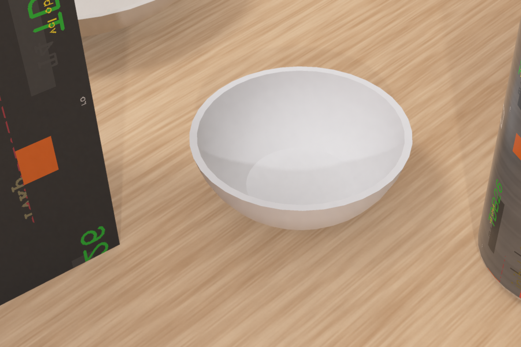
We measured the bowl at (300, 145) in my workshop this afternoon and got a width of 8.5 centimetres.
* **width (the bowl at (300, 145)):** 8.5 centimetres.
